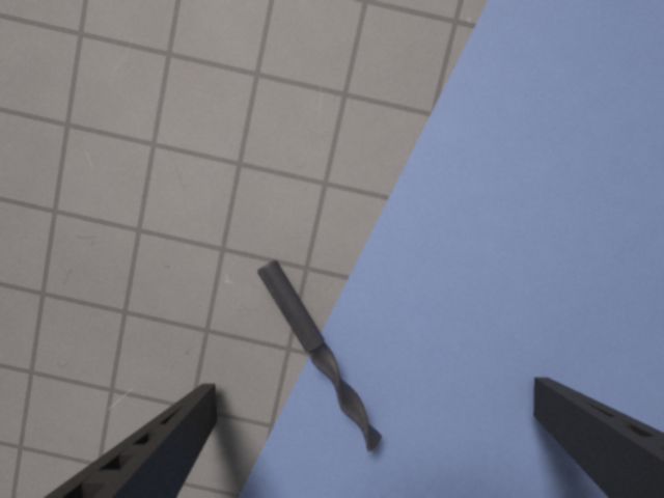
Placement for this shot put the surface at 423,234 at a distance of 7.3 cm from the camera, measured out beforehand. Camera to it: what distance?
7.3 cm

